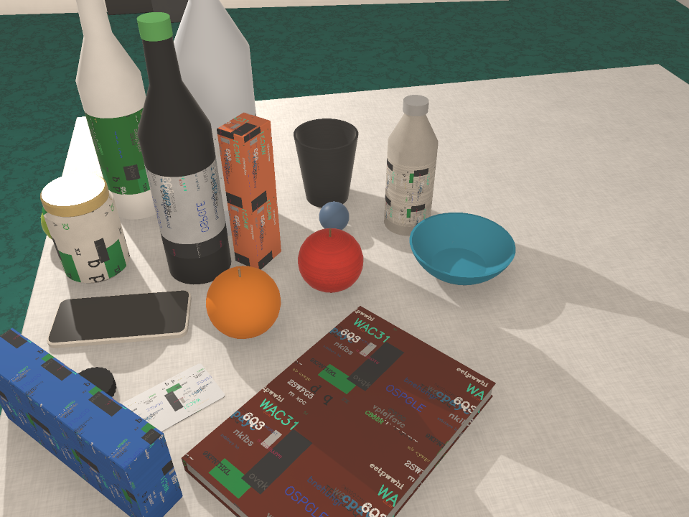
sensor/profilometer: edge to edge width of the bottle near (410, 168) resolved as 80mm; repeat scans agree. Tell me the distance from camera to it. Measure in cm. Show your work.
Actual size = 8.0 cm (as stated)
Opposite edges: (387, 162), (435, 167)
Apparent size = √((435 - 387)² + (167 - 162)²) = 48 px
Focal length ≈ 630 px
Depth = focal length × actual size / apparent size = 630 × 8.0 / 48 = 105.0 cm
